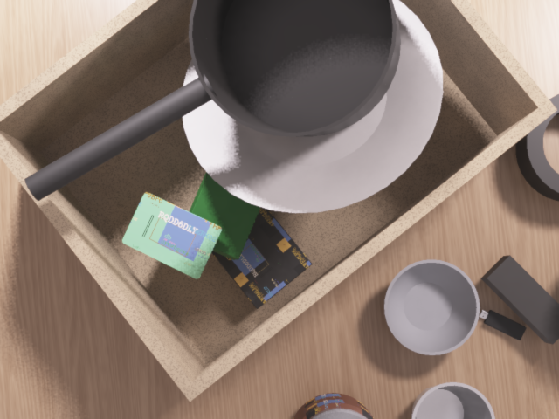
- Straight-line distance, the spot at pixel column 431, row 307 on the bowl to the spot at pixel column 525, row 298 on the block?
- About 93mm apart.
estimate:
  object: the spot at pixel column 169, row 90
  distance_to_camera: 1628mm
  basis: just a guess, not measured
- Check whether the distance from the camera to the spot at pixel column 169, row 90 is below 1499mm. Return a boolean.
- True
